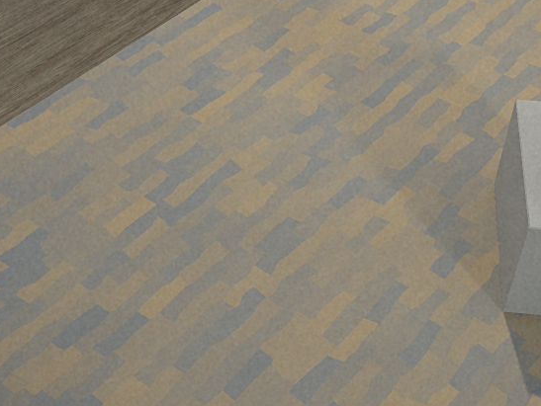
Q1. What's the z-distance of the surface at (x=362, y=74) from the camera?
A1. 79.4cm

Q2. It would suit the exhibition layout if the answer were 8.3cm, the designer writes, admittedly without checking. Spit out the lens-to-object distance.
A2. 79.4cm

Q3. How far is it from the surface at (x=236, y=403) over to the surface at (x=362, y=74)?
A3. 33.8cm

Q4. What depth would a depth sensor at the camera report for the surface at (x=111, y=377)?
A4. 58.5cm

